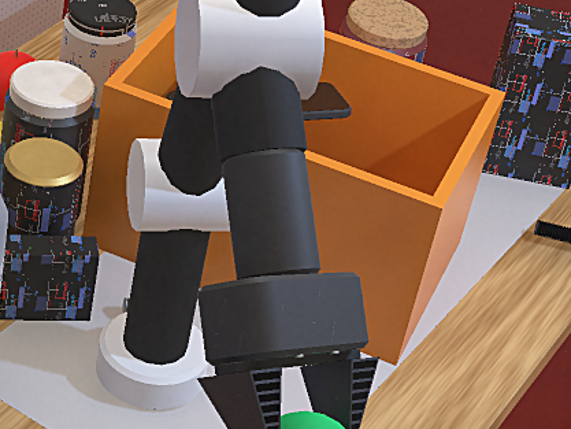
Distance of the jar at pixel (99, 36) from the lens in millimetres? 1638 millimetres.
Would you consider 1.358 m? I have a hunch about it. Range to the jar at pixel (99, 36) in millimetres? 1638 millimetres.
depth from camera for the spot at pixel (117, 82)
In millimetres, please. 1449 millimetres.
